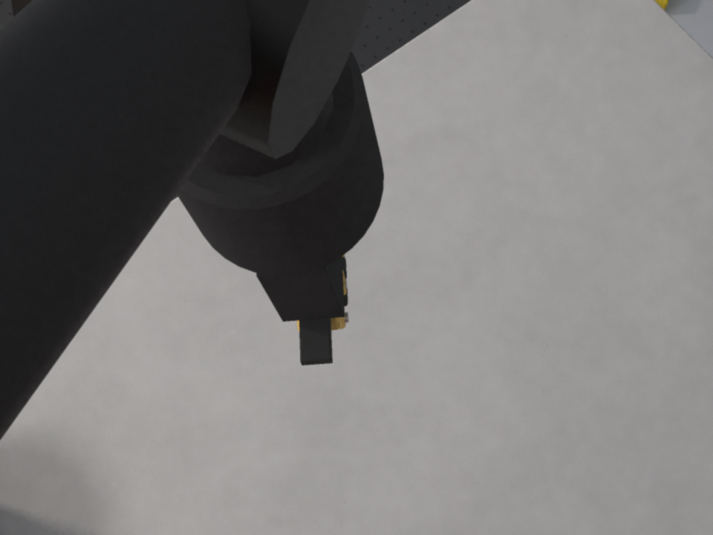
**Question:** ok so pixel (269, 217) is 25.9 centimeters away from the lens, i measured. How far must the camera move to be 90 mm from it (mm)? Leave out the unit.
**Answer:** 169

